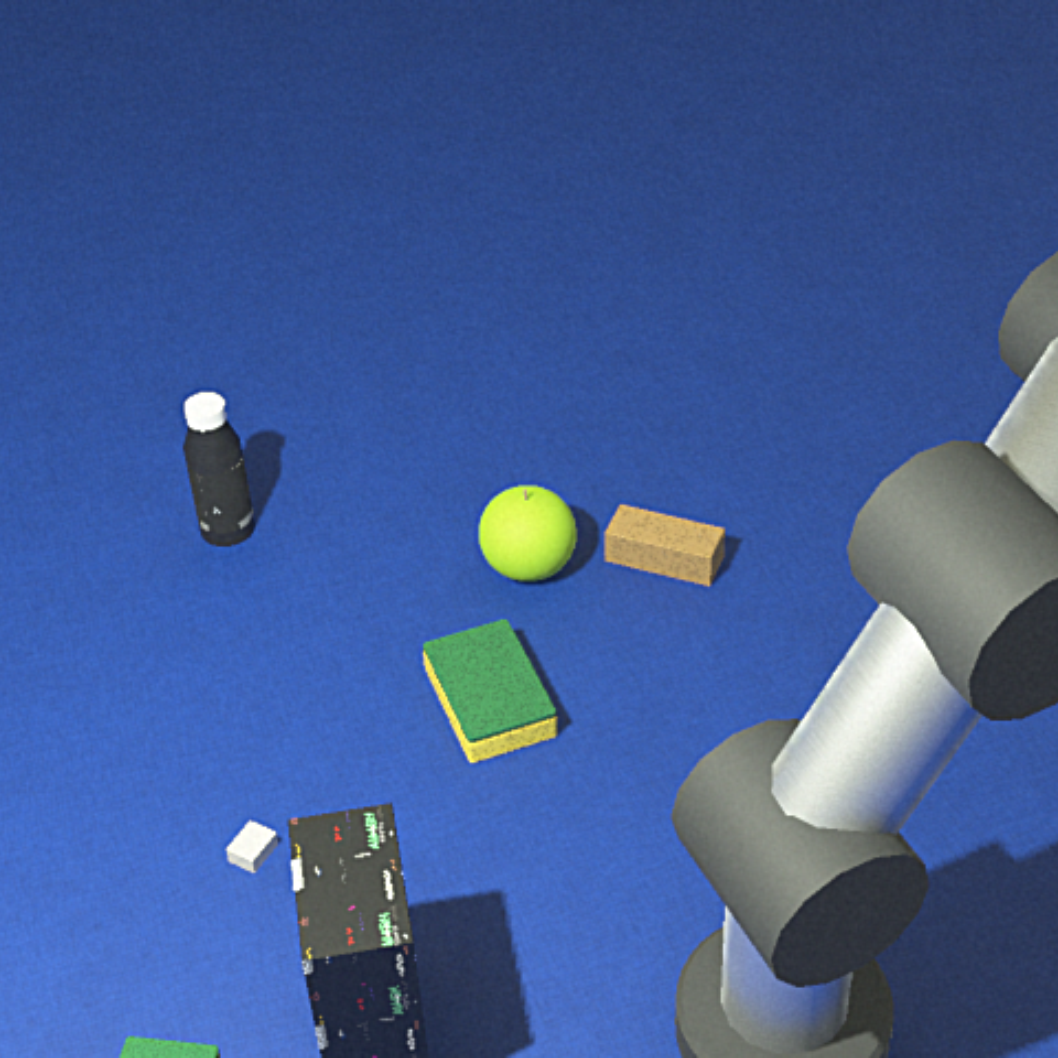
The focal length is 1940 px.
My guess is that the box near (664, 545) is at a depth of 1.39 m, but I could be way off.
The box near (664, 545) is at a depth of 1.51 m.
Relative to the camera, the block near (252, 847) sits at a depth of 1.32 m.
